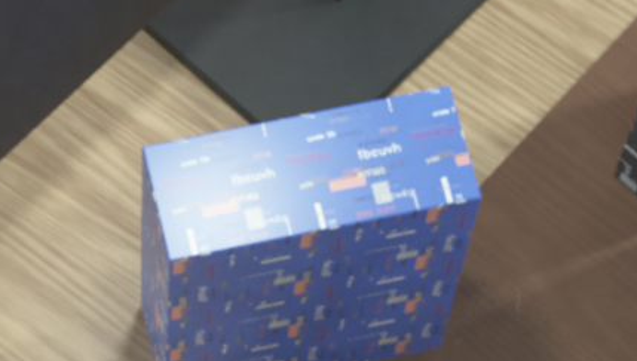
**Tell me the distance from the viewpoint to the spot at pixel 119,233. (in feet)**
Looks like 5.2 feet.

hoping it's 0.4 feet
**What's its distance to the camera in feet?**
Close to 5.2 feet.

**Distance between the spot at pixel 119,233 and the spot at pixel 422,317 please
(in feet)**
~0.6 feet

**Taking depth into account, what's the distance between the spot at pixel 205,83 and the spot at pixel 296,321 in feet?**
About 0.6 feet, straight-line.

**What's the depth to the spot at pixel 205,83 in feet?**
Looks like 5.3 feet.

